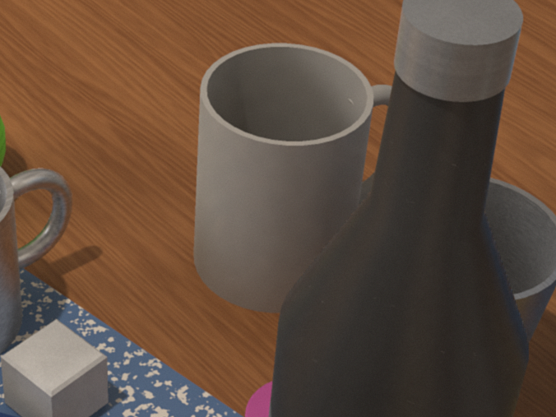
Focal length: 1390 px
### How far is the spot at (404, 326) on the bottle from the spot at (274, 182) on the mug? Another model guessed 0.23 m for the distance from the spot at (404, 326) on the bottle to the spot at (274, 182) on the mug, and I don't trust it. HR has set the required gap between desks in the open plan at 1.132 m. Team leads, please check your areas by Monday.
0.256 m

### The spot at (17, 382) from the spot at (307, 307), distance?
0.244 m

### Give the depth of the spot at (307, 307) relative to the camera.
0.41 m

